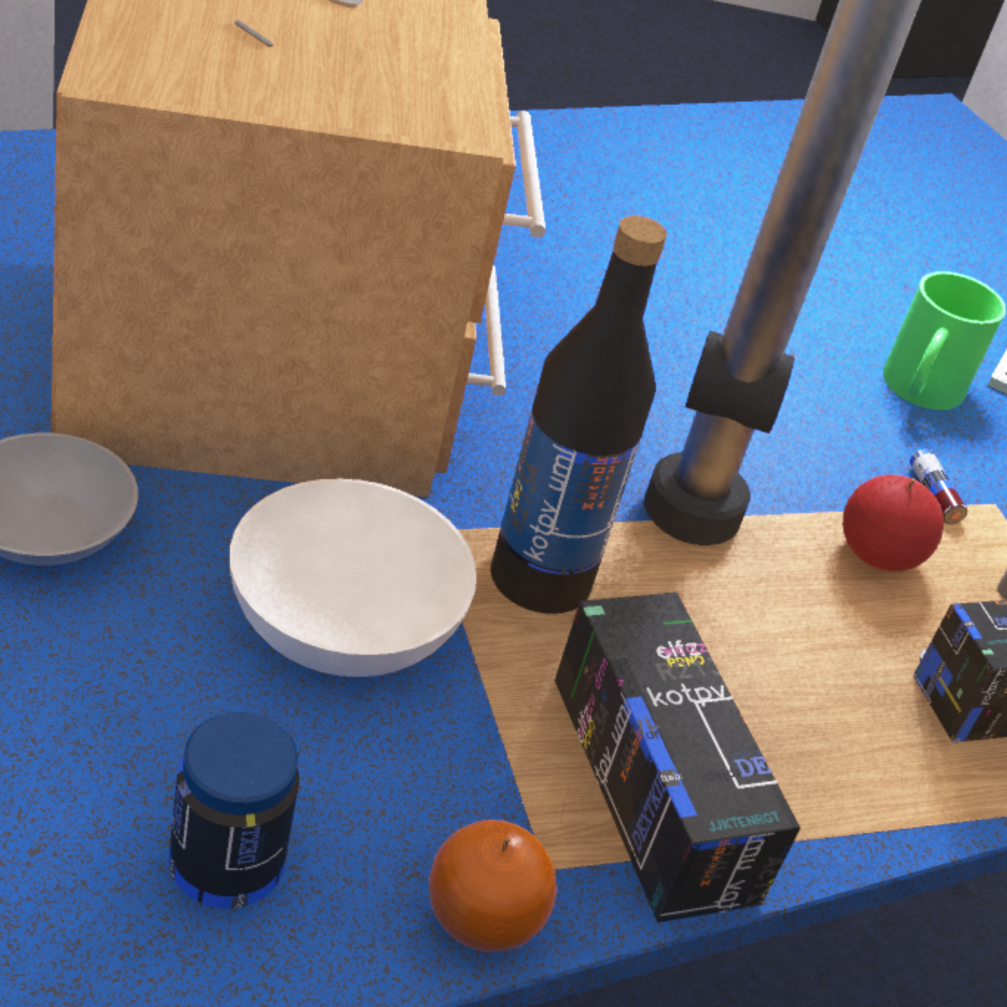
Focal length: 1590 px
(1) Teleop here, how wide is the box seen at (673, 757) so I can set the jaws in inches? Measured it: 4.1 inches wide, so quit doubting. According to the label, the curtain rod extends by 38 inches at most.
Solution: 4.1 inches
